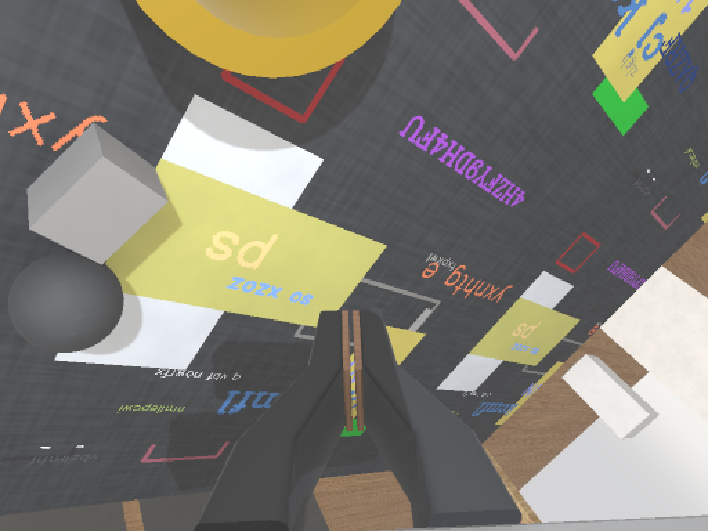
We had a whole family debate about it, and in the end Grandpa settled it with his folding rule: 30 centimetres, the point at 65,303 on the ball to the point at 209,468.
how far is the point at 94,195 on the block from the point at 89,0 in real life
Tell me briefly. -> 8.1 centimetres
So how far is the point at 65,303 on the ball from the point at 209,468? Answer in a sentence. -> That's given as 30 centimetres.
